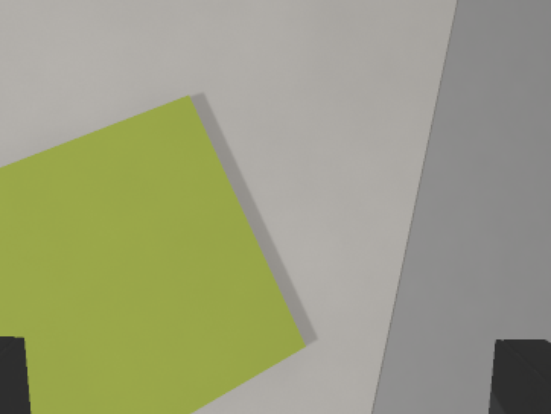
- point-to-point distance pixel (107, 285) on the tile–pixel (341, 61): 0.133 m
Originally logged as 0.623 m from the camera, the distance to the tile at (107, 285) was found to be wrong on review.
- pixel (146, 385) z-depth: 0.188 m
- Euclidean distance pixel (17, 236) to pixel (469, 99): 1.09 m
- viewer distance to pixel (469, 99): 1.126 m
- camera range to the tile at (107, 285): 0.188 m
